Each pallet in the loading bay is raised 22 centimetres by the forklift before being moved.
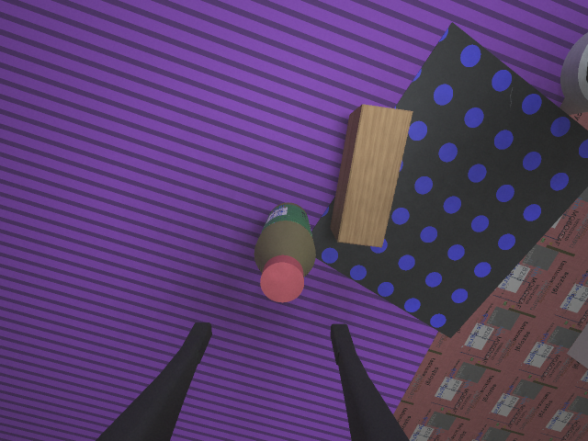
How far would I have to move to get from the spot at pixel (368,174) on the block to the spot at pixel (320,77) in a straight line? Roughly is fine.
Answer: Close to 13 centimetres.
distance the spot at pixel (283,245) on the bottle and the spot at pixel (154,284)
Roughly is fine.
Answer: 26 centimetres or so.
